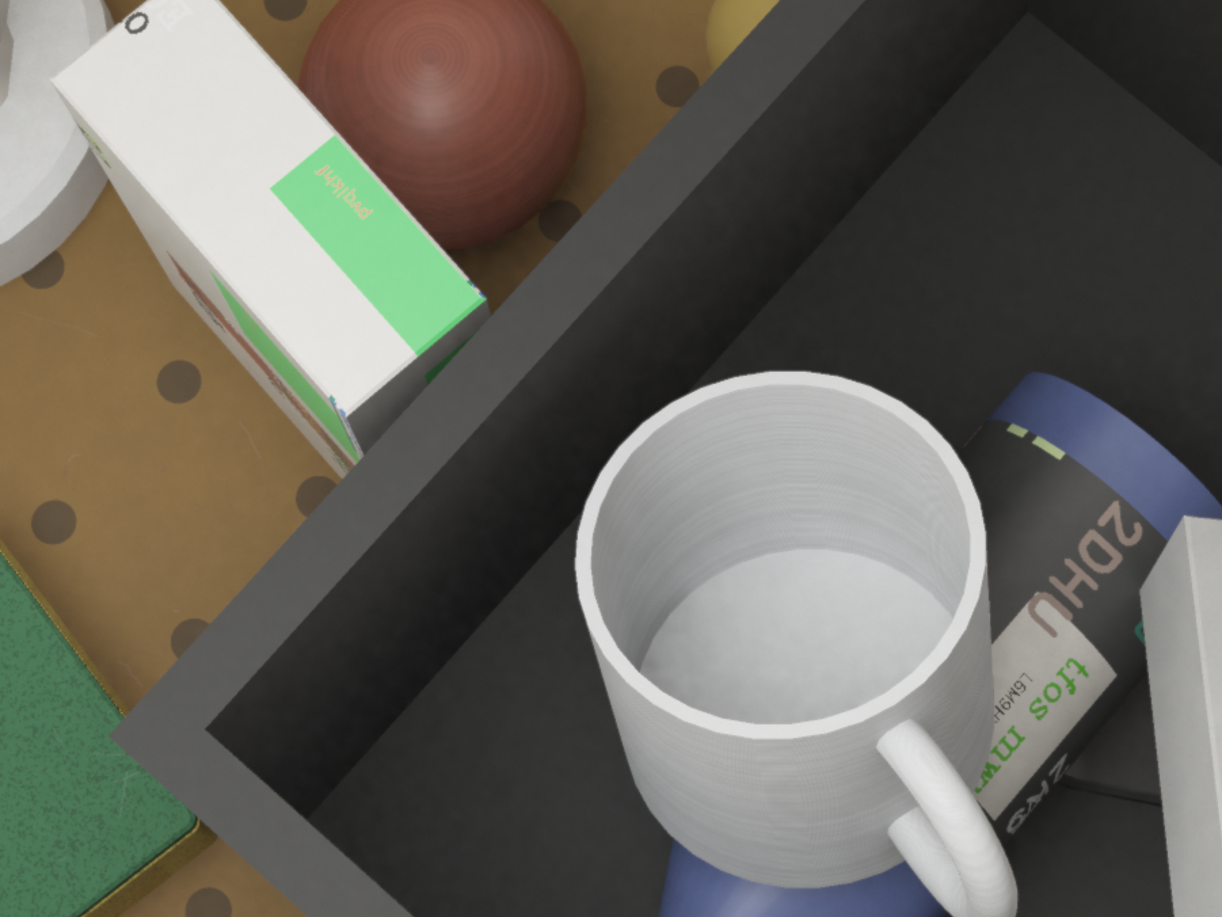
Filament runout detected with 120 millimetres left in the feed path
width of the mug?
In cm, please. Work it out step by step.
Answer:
Depth ≈ 65.5 cm
Endpoints: (604, 677), (990, 643)
Apparent size = √((990 − 604)² + (677 − 643)²) = 387 px
Focal length ≈ 3270 px
Actual size = depth × apparent size / focal length = 65.5 × 387 / 3270 = 7.8 cm
